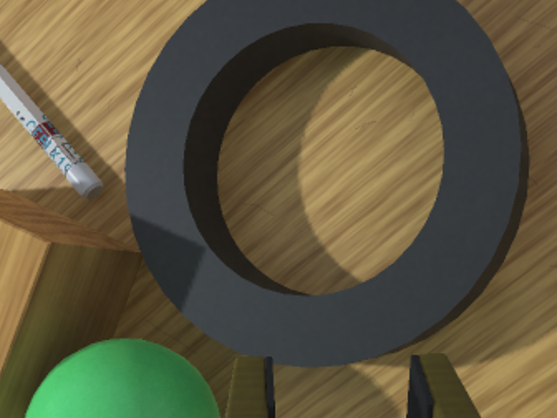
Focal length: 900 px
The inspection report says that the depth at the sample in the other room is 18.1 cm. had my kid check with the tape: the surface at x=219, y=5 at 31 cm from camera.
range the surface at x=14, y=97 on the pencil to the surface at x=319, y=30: 13.2 cm
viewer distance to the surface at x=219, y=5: 31 cm
